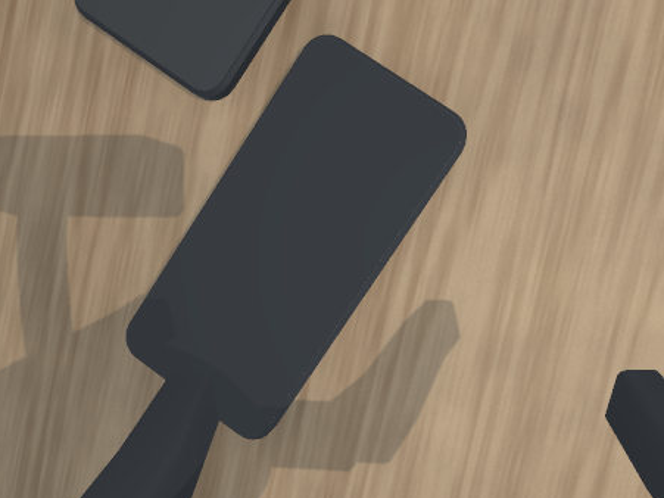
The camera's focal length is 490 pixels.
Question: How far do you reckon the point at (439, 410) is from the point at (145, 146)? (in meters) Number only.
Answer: 0.154

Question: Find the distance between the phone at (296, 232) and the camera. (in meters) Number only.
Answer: 0.184

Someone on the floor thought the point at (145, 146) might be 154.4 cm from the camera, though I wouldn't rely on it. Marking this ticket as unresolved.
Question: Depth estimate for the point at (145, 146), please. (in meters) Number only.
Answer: 0.206

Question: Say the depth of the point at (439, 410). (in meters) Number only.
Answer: 0.18

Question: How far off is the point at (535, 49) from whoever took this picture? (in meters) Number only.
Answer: 0.173

